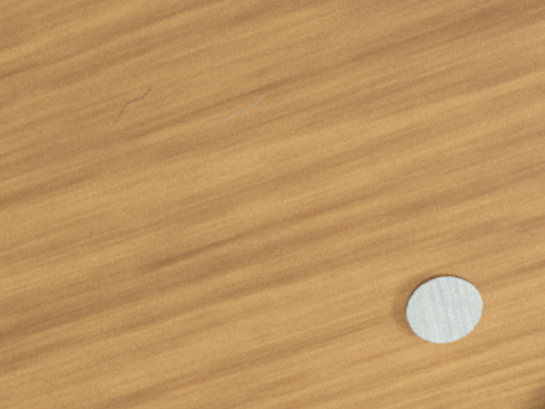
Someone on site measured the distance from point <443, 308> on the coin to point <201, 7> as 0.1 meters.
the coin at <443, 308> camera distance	0.19 meters
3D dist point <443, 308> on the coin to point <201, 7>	0.1 meters
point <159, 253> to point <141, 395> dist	0.05 meters
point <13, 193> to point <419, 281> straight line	0.11 meters
